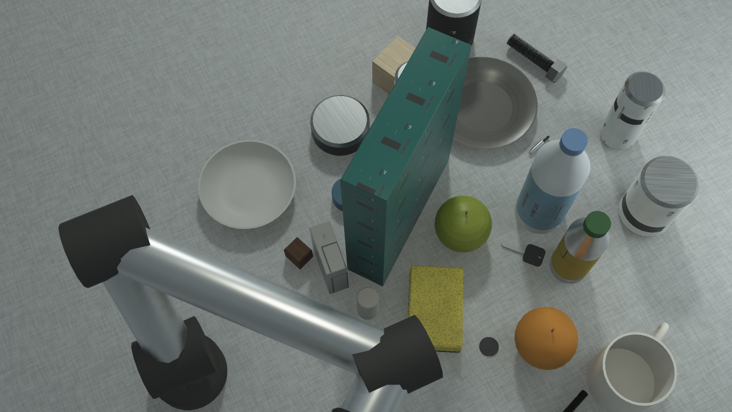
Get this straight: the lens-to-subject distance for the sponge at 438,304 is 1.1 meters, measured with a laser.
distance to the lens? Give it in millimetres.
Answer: It's 1100 mm.
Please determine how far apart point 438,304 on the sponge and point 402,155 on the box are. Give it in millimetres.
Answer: I get 290 mm.
